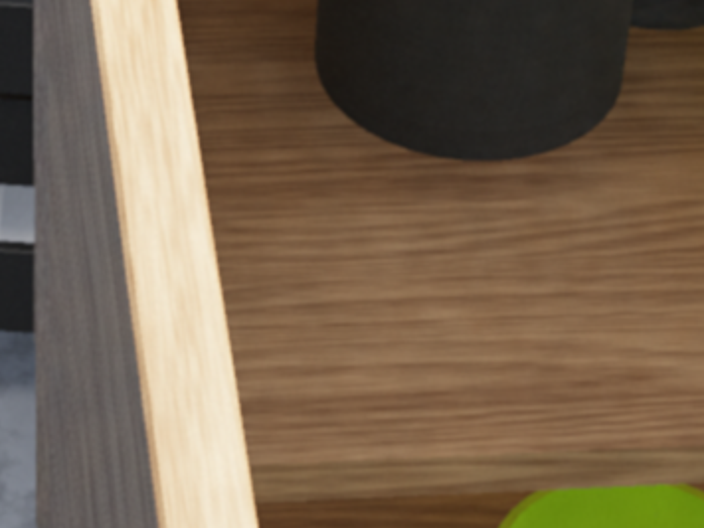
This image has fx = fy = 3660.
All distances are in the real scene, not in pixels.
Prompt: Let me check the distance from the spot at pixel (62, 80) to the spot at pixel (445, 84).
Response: 0.22 metres

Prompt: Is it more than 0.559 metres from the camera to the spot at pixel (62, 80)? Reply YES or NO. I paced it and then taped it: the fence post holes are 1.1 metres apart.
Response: YES

